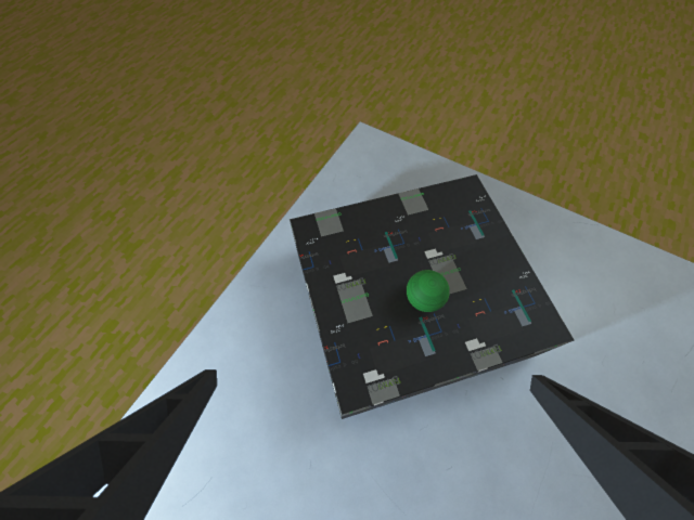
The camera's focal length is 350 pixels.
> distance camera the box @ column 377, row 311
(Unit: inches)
About 13.4 in from the camera.
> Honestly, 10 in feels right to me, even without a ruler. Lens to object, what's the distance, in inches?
Close to 13.4 in.
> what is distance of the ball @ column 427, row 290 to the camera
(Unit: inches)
Depth: 12.2 in.
